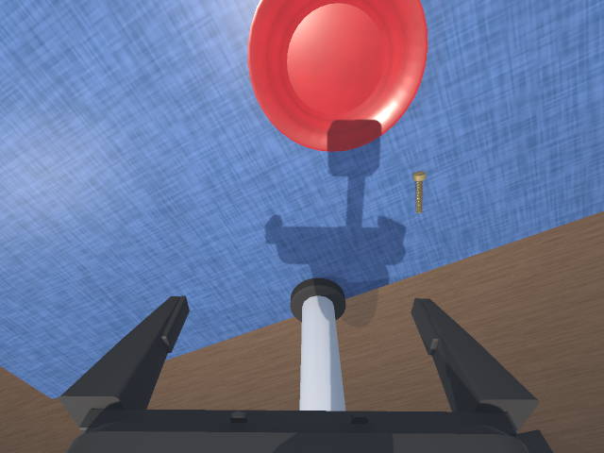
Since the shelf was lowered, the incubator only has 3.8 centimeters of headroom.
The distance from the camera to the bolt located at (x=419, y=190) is 39 centimeters.
